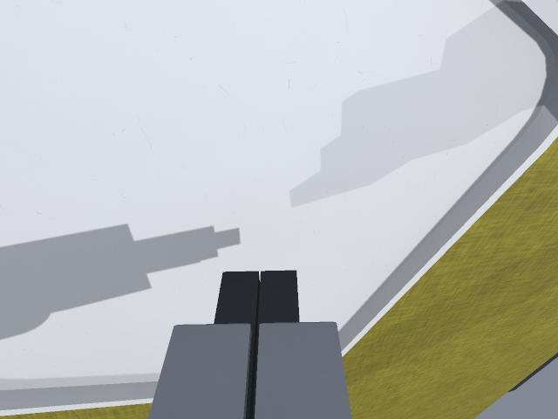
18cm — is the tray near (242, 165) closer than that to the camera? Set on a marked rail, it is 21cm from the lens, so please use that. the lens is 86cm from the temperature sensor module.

No

